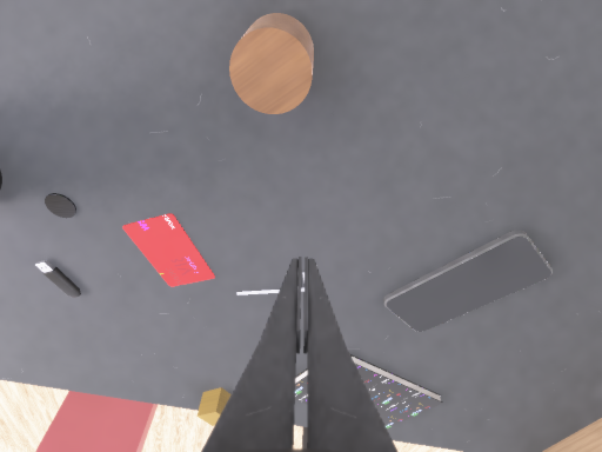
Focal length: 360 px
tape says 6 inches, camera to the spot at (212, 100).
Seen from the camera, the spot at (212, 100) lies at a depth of 6 inches.
